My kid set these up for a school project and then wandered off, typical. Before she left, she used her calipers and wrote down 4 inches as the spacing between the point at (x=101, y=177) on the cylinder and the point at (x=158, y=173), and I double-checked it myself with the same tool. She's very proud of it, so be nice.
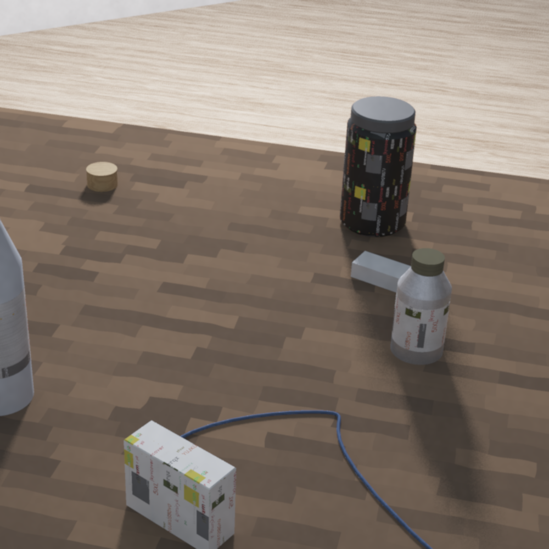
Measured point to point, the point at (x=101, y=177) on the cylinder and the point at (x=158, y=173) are 4 inches apart.
